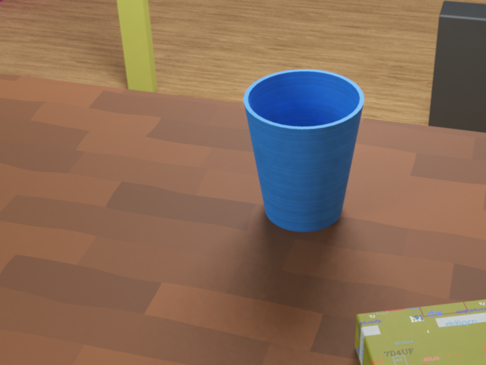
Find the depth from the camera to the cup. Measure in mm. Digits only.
580
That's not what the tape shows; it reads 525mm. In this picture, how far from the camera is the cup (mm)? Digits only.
525
